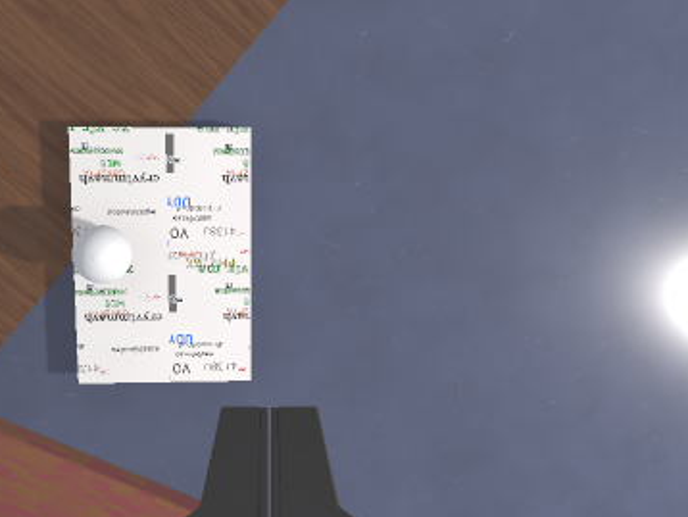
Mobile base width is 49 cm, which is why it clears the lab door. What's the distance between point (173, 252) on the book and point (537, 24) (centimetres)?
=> 31.5 cm
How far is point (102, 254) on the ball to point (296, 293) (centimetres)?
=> 15 cm
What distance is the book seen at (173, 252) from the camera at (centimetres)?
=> 43.5 cm
